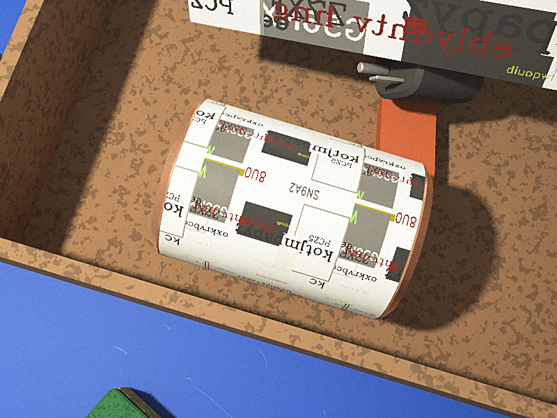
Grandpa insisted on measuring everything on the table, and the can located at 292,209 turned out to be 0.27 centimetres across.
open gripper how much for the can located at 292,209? It looks closer to 7.1 centimetres, so I'd double-check that 0.27 centimetres.
